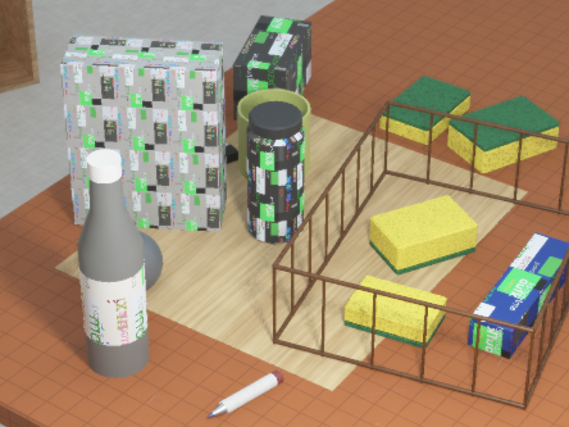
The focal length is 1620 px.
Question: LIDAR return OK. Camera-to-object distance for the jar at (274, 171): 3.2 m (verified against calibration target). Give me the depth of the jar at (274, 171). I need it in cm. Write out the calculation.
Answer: Distance from the camera ≈ 320.0 cm (given)
There's nothing to calculate: the depth is 320.0 cm.
